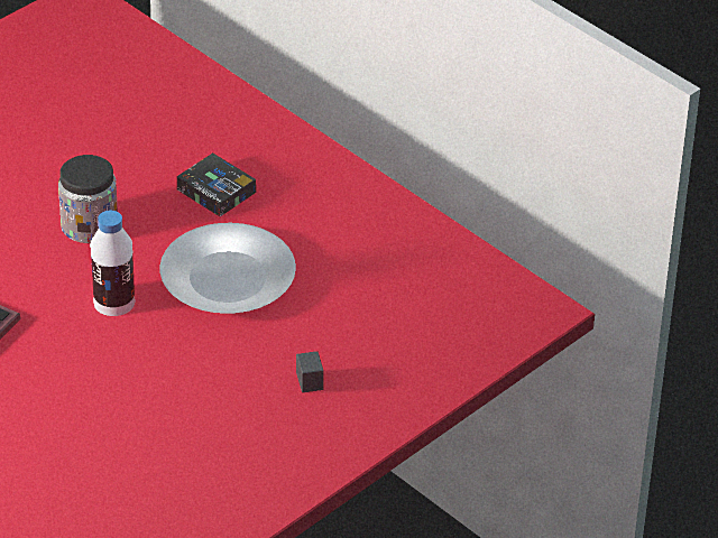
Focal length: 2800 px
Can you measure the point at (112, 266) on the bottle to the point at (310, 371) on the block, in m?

~0.29 m.

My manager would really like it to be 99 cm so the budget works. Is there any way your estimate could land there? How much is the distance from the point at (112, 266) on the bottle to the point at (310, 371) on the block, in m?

~0.29 m.

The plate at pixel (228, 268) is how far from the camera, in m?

~3.64 m.

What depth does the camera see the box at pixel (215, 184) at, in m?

~3.73 m.

